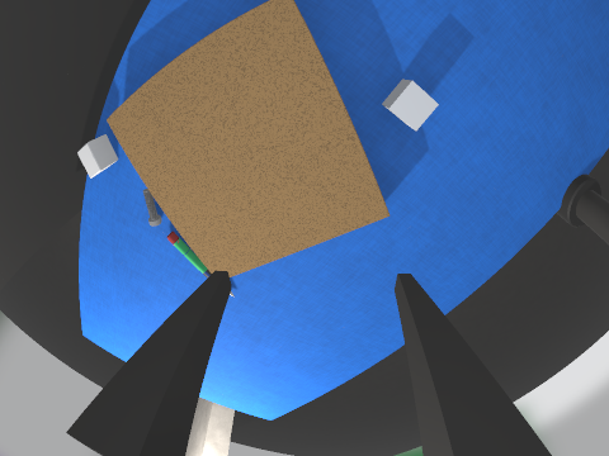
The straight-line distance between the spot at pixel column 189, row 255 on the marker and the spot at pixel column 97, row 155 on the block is 7.4 in.
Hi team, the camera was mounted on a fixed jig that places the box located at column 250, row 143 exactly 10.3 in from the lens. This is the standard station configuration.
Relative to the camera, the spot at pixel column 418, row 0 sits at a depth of 7.9 in.
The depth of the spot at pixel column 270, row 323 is 17.8 in.
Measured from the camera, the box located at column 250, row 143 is 10.3 in away.
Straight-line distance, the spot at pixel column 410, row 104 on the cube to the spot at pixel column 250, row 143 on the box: 6.2 in.
